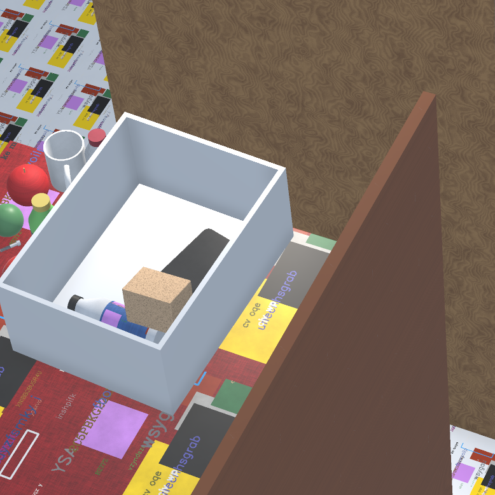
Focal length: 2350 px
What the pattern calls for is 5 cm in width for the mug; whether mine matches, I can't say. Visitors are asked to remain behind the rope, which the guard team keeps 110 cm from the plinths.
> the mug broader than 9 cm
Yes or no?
no
